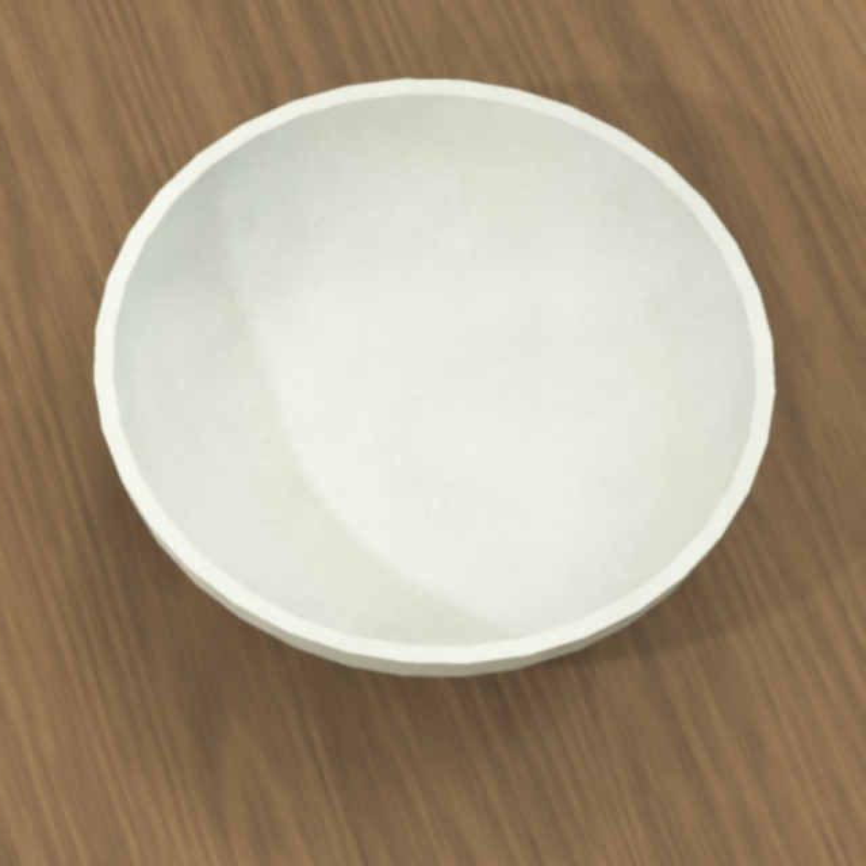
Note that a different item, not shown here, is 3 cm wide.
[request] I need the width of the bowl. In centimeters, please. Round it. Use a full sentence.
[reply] In reality, the bowl is 11 cm wide.
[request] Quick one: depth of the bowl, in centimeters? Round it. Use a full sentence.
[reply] The distance from the camera to the bowl is 77 cm.
